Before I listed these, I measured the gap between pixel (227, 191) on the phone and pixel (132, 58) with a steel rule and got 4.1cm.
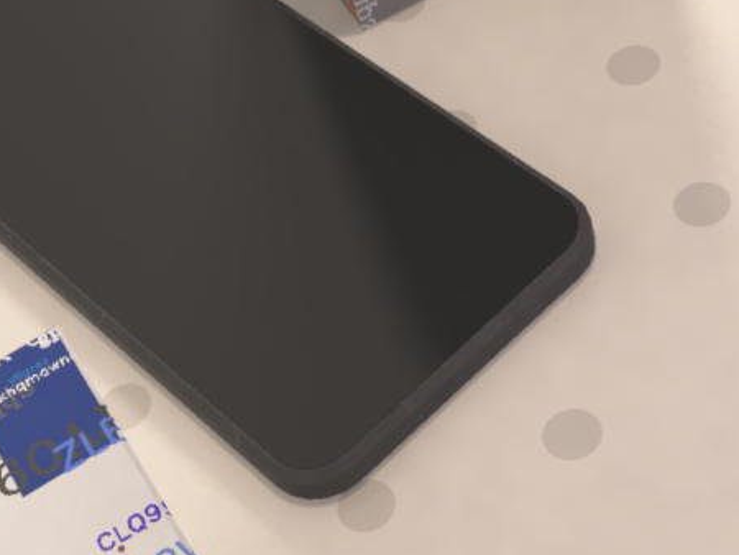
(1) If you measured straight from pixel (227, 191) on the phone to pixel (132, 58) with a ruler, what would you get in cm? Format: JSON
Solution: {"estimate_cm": 4.1}
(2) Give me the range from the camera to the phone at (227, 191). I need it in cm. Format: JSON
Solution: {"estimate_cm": 36.5}
